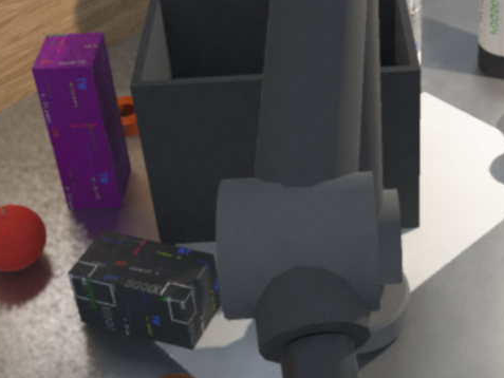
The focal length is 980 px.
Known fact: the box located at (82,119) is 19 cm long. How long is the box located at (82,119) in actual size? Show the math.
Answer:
Physical size ≈ 19.0 cm (given)
So the length is 19.0 cm.
